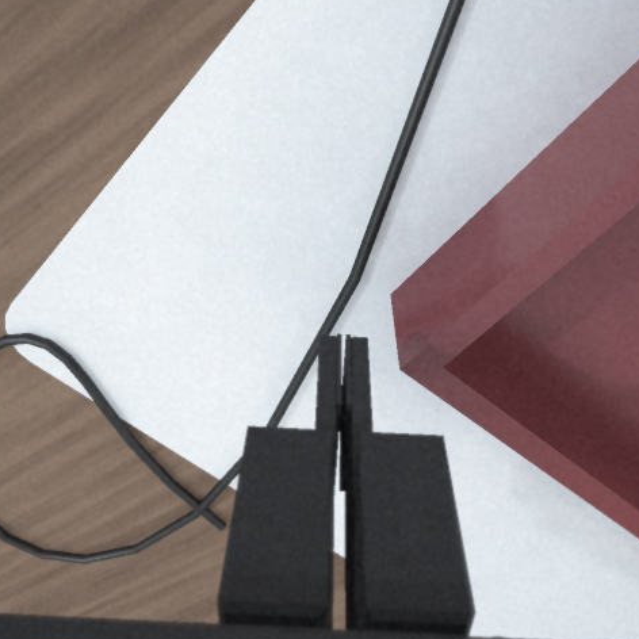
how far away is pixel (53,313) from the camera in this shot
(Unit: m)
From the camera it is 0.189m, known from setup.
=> 0.189 metres
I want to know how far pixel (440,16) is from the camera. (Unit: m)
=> ~0.142 metres
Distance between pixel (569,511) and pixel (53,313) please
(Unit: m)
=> ~0.181 metres
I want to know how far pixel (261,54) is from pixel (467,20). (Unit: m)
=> ~0.046 metres
